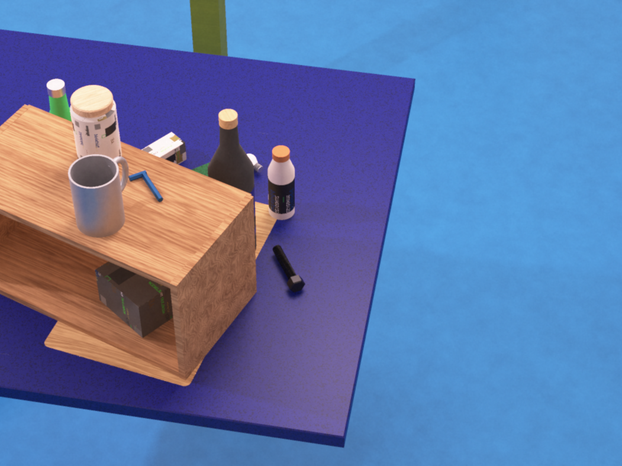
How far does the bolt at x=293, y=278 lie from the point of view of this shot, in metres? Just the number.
2.26

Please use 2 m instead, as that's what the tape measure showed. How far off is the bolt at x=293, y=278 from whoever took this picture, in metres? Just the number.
2

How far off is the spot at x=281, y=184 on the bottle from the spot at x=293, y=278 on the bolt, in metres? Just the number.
0.16

